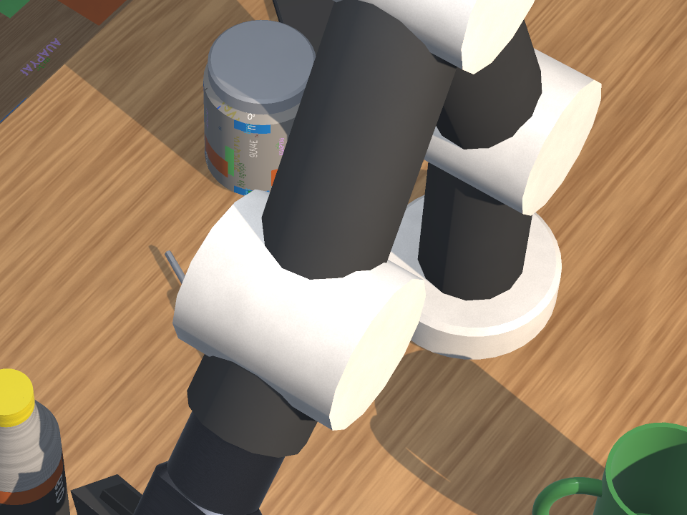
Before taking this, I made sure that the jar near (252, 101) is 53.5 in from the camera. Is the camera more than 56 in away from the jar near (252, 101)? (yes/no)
No.
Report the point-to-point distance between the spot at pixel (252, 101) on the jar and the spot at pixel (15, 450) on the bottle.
10.9 in.
